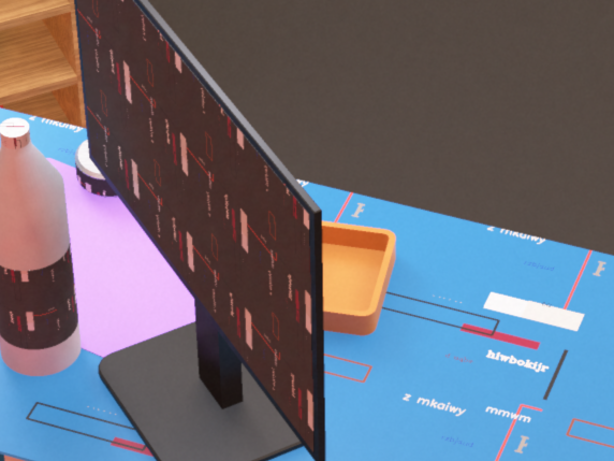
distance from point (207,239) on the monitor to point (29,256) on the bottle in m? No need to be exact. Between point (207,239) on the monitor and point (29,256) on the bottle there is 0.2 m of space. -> 0.2 m.
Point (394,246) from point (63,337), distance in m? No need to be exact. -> About 0.4 m.
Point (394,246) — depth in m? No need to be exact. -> About 2.6 m.
